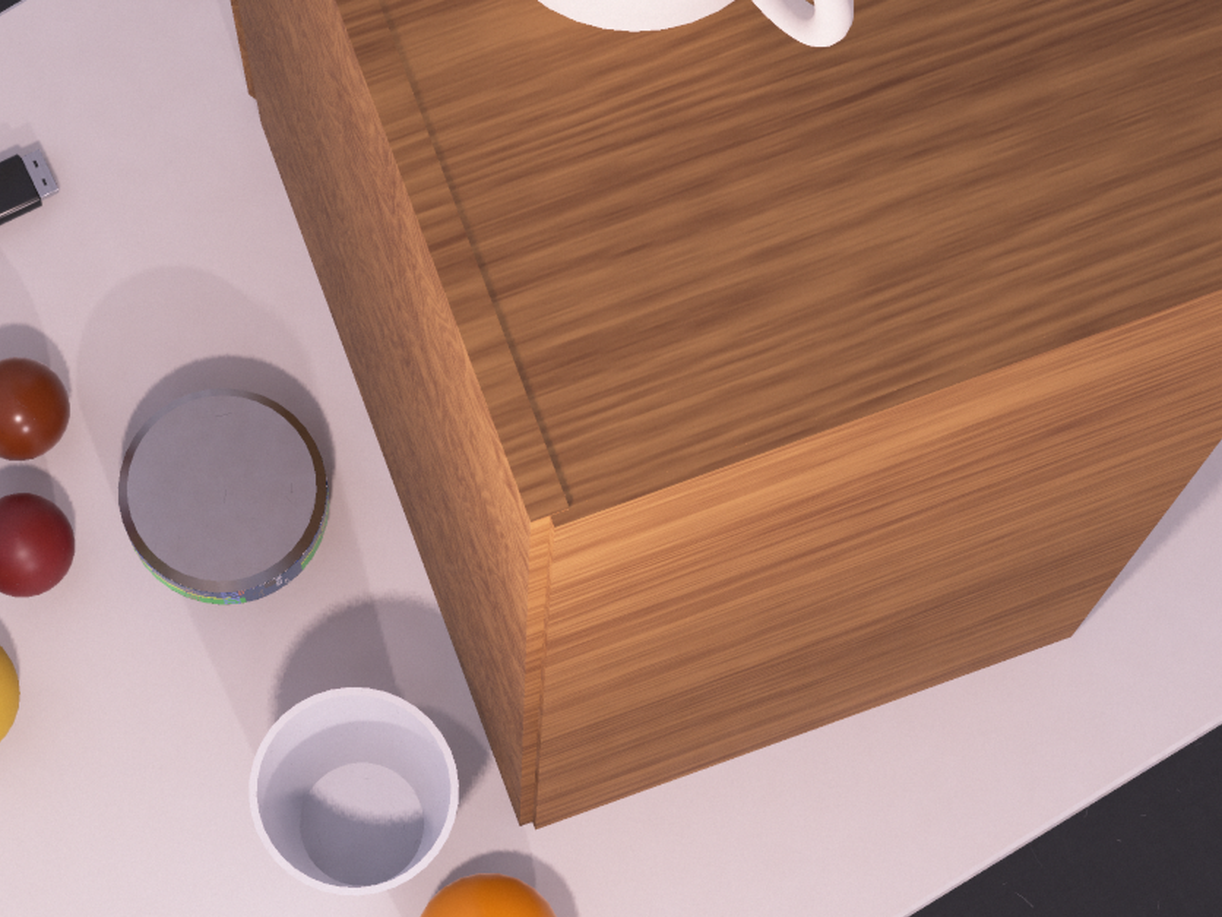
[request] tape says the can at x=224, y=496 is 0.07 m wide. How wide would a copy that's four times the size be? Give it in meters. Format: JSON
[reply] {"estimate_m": 0.28}
